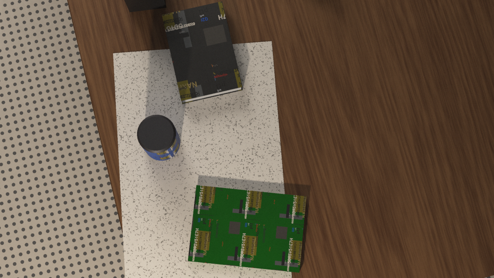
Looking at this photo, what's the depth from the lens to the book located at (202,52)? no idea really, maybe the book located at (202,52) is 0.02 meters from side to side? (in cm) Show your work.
Actual span ≈ 12.5 cm
Opposite edges: (171, 59), (232, 45)
Span in the image = sqrt((232 - 171)^2 + (59 - 45)^2) = 63 px
Focal length ≈ 870 px
Depth = focal length * actual span / span in the image = 870 * 12.5 / 63 = 172.6 cm
